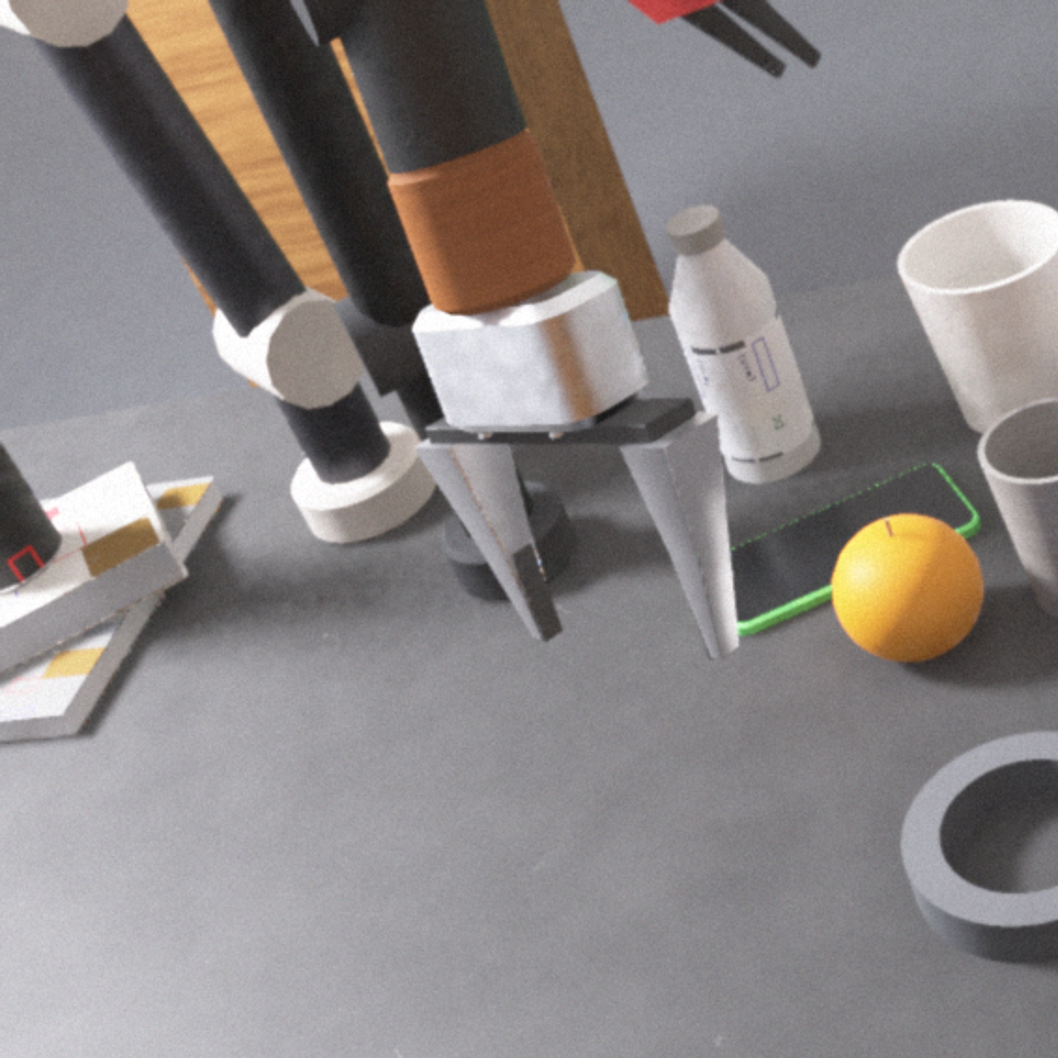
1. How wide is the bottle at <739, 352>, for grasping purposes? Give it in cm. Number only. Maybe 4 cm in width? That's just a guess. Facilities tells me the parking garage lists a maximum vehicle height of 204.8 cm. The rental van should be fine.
5.5
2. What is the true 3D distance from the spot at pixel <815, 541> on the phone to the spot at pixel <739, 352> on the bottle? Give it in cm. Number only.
11.4
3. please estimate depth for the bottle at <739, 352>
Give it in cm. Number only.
103.6
